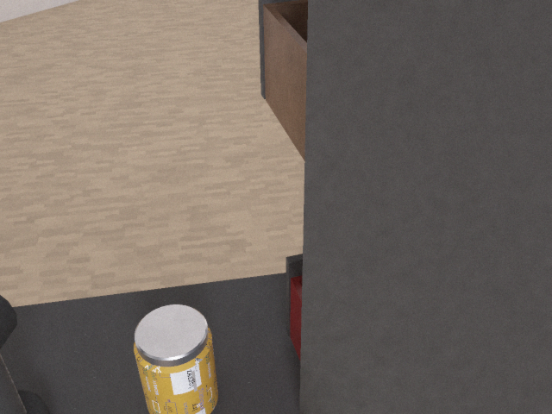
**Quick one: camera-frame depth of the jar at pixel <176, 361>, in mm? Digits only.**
636

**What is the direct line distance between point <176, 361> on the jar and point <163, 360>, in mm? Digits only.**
14

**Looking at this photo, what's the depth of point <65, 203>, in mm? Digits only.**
2187

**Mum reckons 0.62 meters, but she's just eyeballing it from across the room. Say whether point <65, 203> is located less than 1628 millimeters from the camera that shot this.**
No

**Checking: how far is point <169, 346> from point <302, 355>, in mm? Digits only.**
145

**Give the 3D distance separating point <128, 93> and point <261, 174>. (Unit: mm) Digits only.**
992

